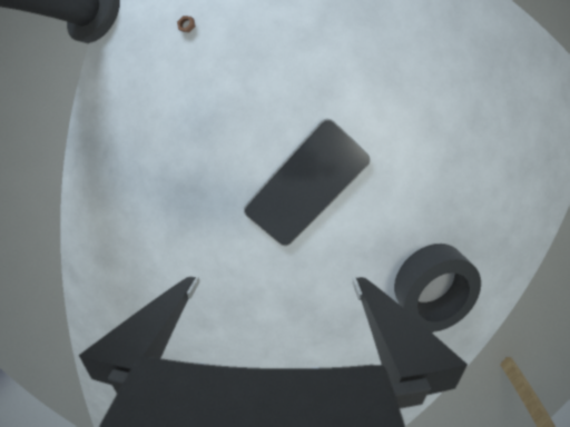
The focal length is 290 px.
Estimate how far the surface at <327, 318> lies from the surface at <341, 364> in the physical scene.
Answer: about 0.105 meters
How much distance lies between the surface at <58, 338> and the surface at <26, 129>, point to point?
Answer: about 1.773 meters
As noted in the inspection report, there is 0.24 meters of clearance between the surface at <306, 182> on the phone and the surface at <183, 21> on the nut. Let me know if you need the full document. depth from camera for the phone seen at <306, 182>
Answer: about 0.311 meters
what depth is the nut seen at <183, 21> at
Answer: about 0.264 meters
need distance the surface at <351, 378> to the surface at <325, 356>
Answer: about 0.384 meters
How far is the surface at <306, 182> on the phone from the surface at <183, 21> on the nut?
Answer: 0.24 meters
